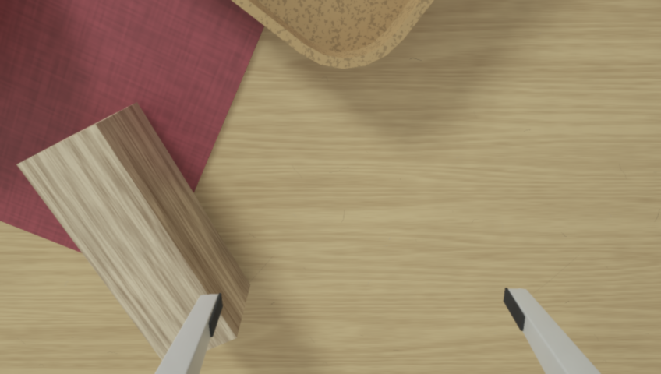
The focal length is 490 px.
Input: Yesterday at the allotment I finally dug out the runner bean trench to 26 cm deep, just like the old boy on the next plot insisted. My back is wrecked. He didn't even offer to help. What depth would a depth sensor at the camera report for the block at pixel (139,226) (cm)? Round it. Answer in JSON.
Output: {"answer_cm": 24}
